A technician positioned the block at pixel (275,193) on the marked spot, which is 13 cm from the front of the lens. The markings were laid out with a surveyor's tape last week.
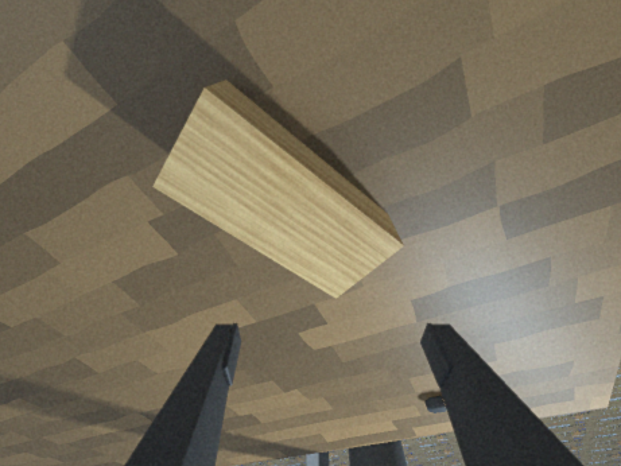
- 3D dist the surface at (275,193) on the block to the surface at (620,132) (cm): 19
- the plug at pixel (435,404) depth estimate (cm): 30
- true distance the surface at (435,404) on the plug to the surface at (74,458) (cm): 58
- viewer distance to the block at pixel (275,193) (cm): 13
